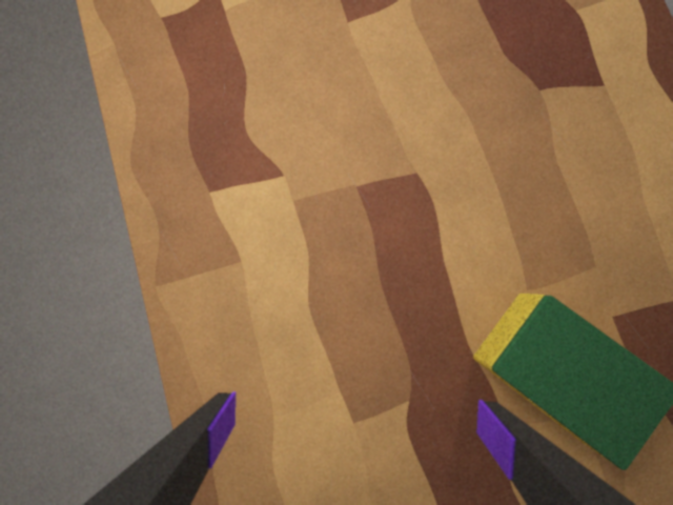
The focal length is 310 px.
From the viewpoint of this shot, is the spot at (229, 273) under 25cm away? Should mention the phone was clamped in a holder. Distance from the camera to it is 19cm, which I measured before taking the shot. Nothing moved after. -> Yes.
